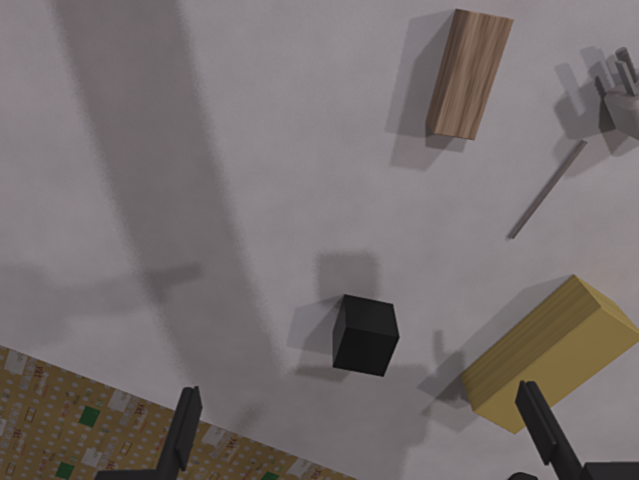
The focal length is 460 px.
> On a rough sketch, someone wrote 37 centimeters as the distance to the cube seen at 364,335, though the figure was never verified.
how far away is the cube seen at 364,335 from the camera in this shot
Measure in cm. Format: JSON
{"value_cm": 26.9}
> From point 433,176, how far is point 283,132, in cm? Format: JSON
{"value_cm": 8.6}
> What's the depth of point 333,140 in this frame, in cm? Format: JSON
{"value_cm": 24.7}
